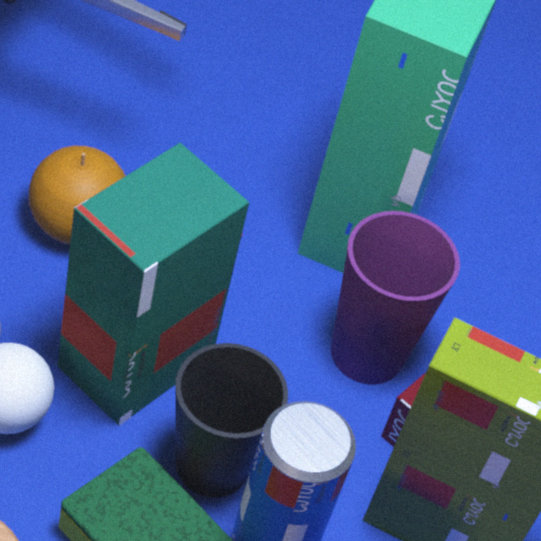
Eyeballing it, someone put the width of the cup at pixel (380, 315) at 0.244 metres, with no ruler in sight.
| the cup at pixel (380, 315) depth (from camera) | 0.992 metres |
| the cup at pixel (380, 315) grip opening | 0.065 metres |
